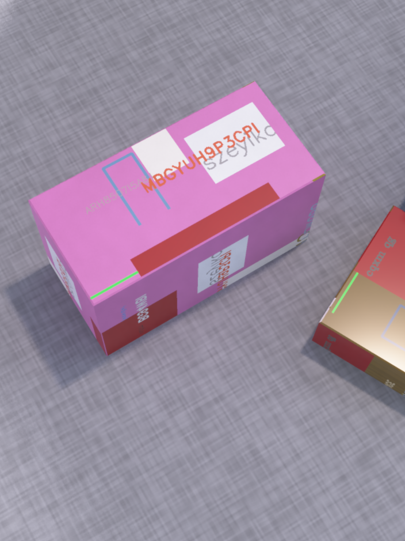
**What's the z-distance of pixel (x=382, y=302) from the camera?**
That's 48.5cm.

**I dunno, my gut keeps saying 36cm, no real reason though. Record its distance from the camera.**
I'd say 48.5cm.

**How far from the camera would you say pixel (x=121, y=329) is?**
Its depth is about 48cm.

